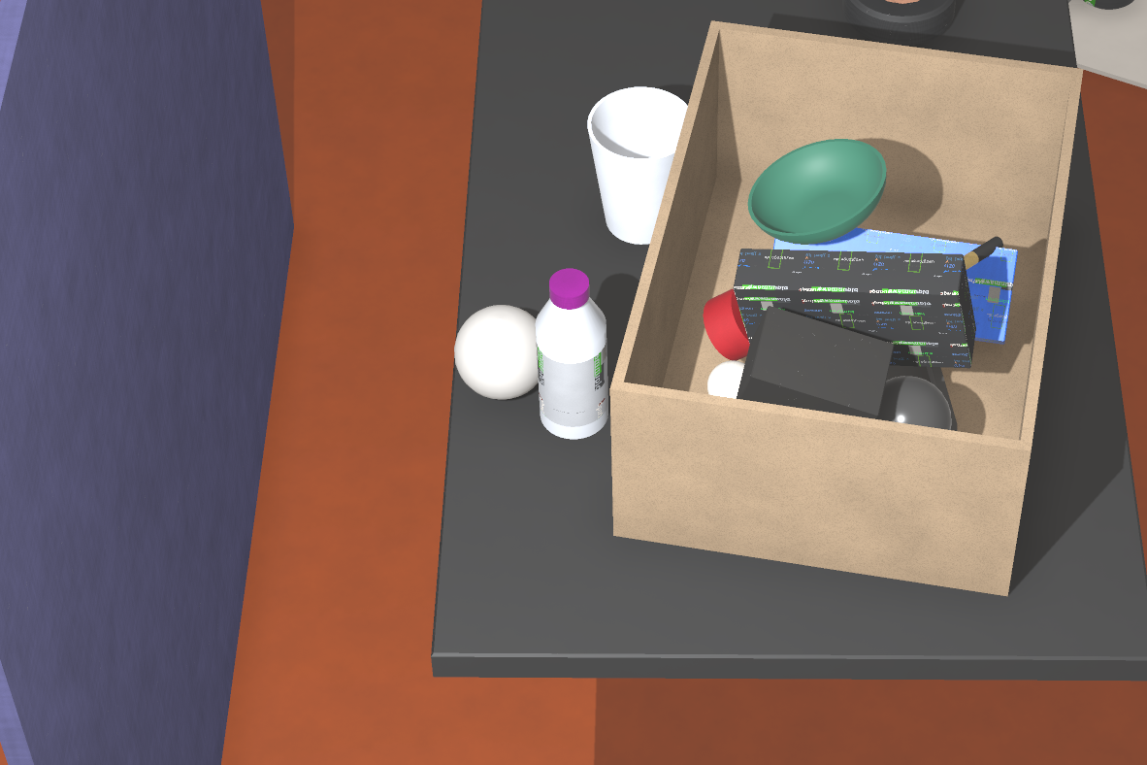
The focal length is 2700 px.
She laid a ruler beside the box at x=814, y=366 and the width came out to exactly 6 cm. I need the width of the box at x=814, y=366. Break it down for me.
Actual size = 6.0 cm, as given
No estimate is needed, so the answer is 6.0 cm.
